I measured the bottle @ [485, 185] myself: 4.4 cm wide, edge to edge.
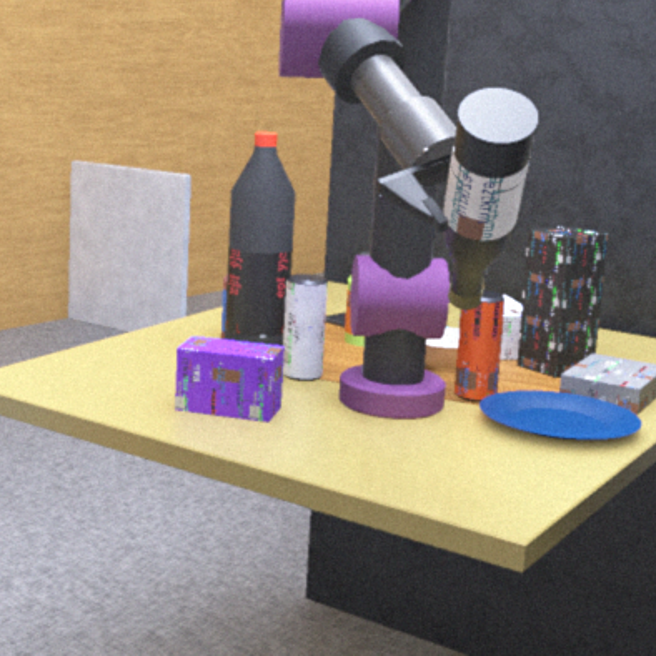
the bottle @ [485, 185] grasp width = 4.4 cm
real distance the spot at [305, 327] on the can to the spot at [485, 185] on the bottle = 51 cm
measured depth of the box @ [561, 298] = 131 cm
